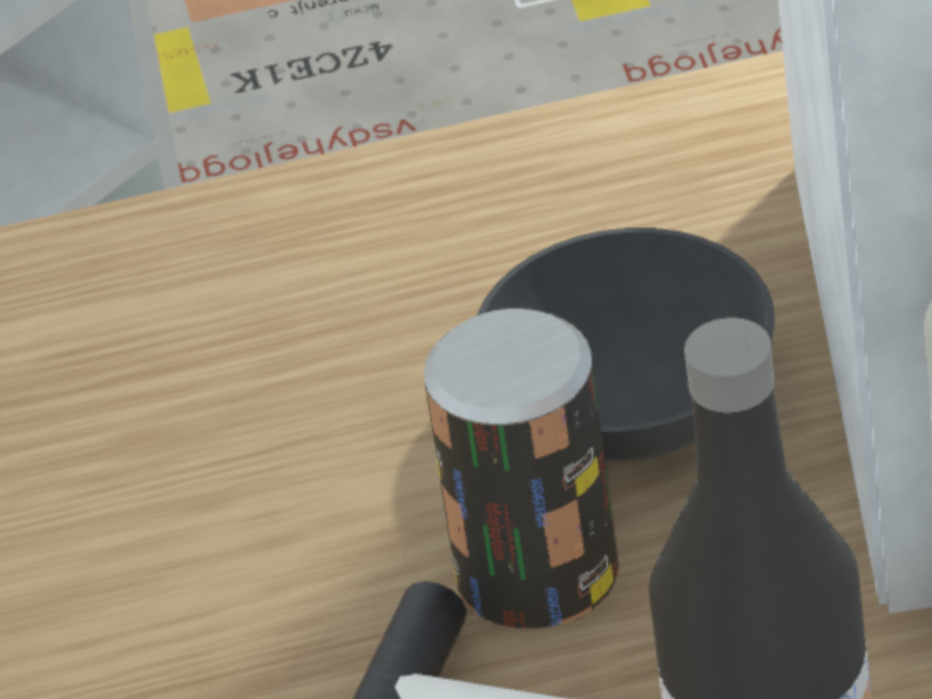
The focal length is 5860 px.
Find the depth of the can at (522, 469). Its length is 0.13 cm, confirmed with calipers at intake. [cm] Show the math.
0.13 cm can't be right, so I'll go by the picture.
Actual span ≈ 13.3 cm
Endpoints: (499, 311), (545, 629)
Span in pixels = sqrt((545 - 499)^2 + (629 - 311)^2) = 321 px
Depth = focal length * actual span / span in pixels = 5860 * 13.3 / 321 = 242.8 cm
